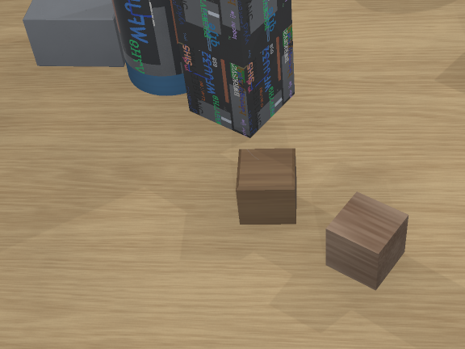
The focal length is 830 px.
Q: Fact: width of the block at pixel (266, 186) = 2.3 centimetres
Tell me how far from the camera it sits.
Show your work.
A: Actual span = 2.3 cm, as given
Endpoints: (236, 186), (296, 186)
Span in pixels = 296 - 236 = 60 px
Depth = focal length * actual span / span in pixels = 830 * 2.3 / 60 = 31.8 cm
